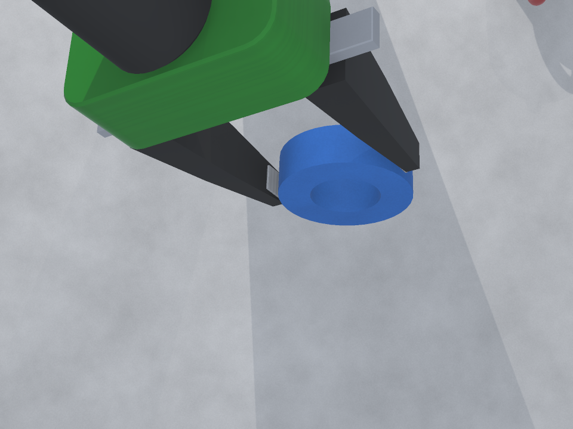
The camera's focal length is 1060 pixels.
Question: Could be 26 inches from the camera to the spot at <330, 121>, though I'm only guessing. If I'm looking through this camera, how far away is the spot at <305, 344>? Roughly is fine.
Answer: 32 inches

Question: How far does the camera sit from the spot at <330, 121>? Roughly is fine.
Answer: 33 inches

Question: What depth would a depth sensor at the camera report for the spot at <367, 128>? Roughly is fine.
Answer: 17 inches

